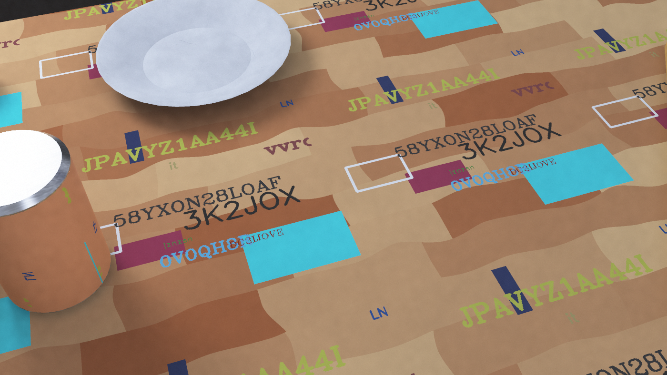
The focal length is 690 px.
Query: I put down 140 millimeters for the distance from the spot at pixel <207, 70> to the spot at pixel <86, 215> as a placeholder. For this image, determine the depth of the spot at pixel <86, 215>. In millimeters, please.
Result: The spot at pixel <86, 215> has a depth from the camera of 453 millimeters.
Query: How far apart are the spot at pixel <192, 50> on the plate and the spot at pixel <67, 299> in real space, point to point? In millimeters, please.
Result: Going straight from the spot at pixel <192, 50> on the plate to the spot at pixel <67, 299> covers 298 millimeters.
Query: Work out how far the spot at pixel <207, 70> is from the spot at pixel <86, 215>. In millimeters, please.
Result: In the real scene, the spot at pixel <207, 70> and the spot at pixel <86, 215> are separated by 242 millimeters, point to point.
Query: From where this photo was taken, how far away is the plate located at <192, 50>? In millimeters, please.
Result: The plate located at <192, 50> sits 675 millimeters from the camera.
